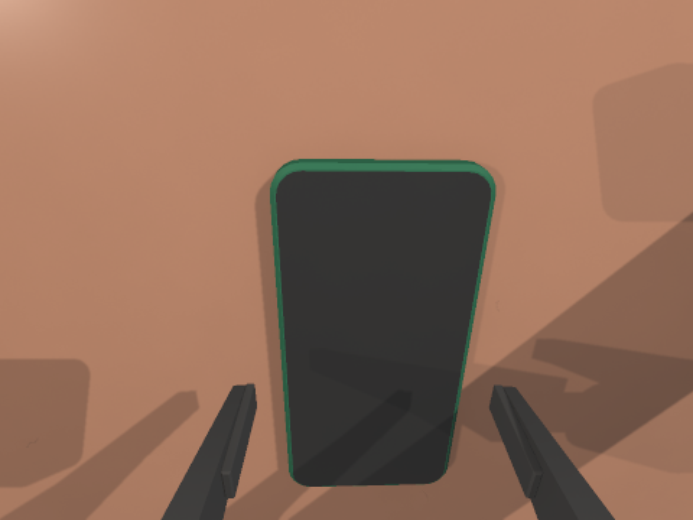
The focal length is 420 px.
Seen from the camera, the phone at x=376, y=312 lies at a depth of 14.2 centimeters.
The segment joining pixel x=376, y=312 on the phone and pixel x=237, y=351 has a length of 5.6 centimeters.
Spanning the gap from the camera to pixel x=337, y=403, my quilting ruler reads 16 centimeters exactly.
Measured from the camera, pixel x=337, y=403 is 16 centimeters away.
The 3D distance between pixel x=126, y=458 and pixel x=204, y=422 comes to 4.1 centimeters.
